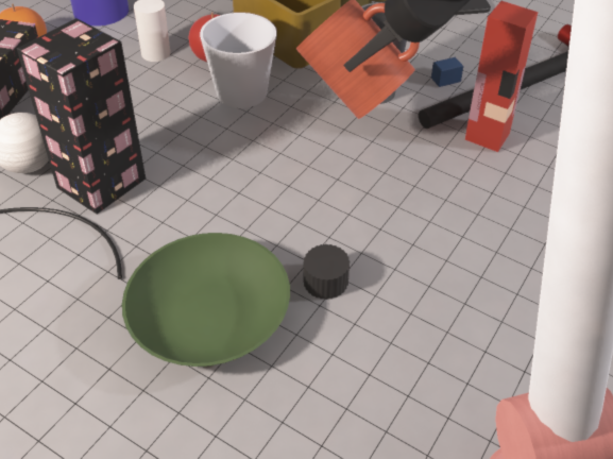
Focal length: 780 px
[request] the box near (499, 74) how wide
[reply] 5 centimeters
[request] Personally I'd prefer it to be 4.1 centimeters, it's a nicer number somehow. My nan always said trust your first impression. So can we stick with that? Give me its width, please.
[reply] 5 centimeters
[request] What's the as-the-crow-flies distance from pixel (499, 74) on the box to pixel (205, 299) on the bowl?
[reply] 40 centimeters
